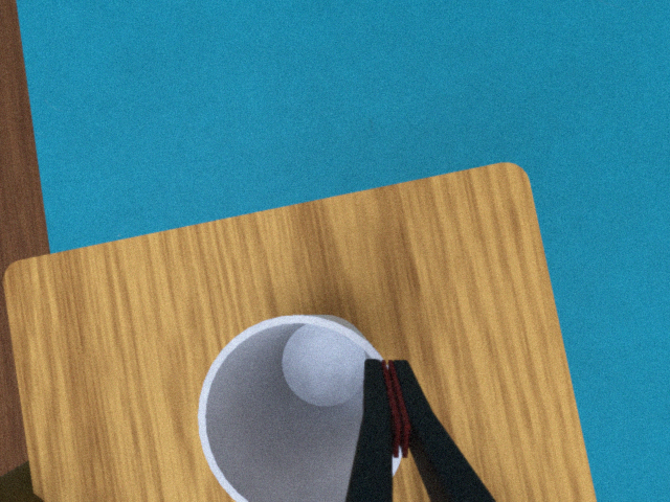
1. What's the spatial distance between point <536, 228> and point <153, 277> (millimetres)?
Roughly 233 millimeters.
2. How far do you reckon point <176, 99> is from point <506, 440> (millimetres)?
Roughly 286 millimeters.
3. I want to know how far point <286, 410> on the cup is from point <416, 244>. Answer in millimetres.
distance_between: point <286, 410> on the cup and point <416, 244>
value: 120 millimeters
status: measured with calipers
120 millimeters.
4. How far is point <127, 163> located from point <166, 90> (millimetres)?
Roughly 54 millimeters.
